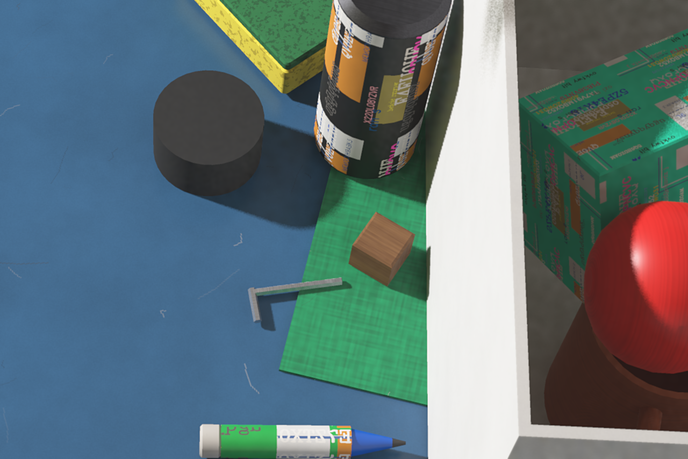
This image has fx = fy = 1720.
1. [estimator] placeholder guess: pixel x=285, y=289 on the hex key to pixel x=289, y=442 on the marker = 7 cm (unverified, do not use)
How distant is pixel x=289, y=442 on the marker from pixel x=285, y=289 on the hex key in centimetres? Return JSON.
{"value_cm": 8}
